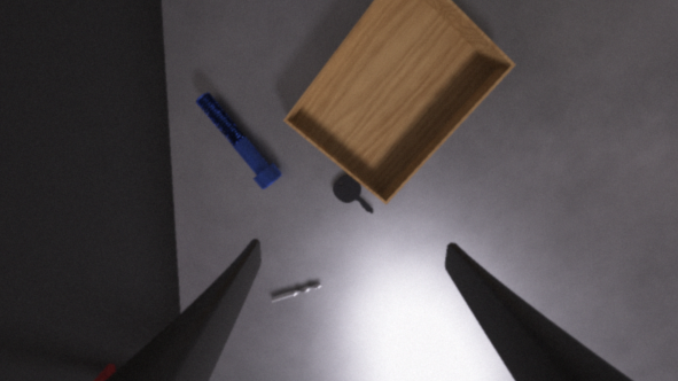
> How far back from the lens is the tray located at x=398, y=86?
Approx. 25.4 centimetres
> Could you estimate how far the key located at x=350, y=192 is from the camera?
Approx. 27.9 centimetres
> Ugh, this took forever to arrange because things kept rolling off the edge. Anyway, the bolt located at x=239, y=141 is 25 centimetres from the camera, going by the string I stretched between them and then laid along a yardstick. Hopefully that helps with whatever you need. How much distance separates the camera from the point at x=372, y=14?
Approx. 23.9 centimetres
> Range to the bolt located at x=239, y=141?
25 centimetres
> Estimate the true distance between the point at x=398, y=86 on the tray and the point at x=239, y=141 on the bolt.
Approx. 15.5 centimetres
